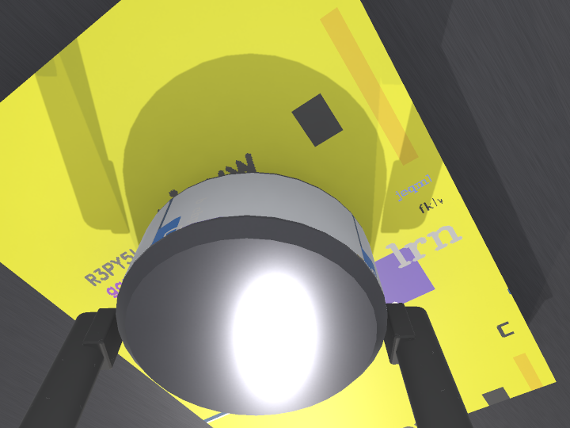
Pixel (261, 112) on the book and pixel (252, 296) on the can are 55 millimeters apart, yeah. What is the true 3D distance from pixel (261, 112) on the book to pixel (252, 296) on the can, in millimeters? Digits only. 55
